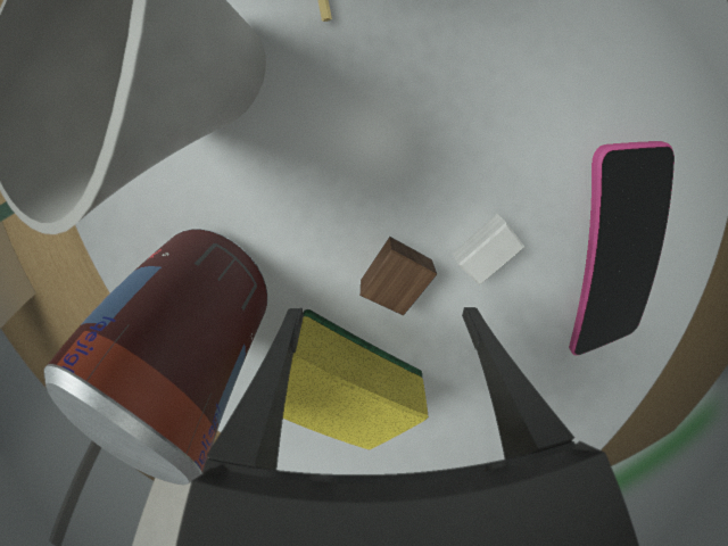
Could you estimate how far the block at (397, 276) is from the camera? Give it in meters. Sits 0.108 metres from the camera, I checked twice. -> The stated value is 0.108 metres.
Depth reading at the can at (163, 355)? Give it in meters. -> It's 0.061 metres away.
